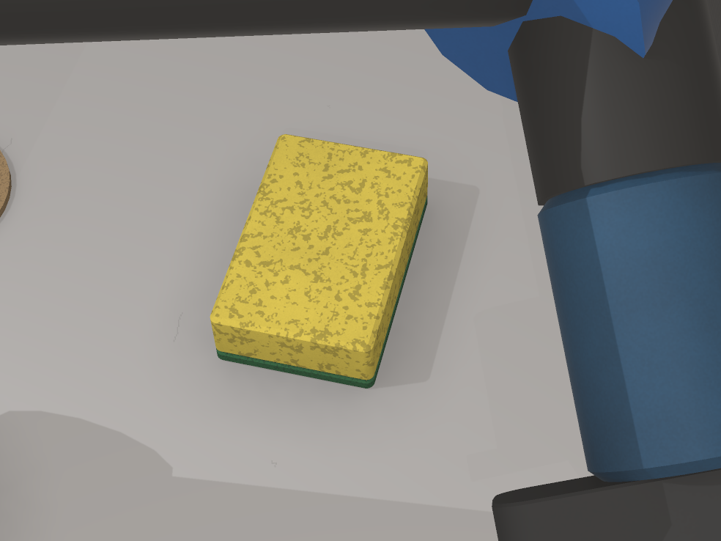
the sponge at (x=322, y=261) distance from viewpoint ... 673 mm
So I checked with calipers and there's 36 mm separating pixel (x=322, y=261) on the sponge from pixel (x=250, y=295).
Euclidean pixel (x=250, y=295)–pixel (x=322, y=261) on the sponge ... 36 mm
